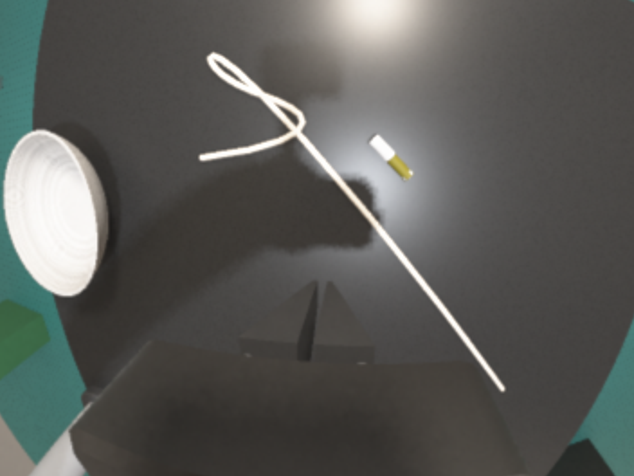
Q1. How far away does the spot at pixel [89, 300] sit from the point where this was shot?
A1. It's roughly 0.331 m from the lens.

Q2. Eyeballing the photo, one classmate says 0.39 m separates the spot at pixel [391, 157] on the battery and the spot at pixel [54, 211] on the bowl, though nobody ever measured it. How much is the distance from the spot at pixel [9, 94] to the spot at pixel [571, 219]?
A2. ~2.488 m

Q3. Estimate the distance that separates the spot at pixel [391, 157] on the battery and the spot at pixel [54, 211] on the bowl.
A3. Just about 0.379 m.

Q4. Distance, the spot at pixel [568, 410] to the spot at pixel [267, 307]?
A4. About 0.47 m, straight-line.

